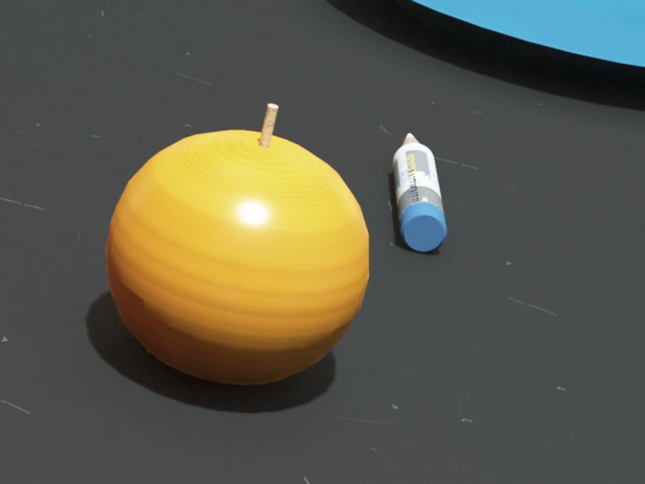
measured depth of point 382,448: 38.4 cm
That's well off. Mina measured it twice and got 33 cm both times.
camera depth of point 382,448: 33 cm
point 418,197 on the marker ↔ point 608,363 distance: 7.1 cm
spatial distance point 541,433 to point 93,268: 10.9 cm
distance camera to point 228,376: 32.4 cm
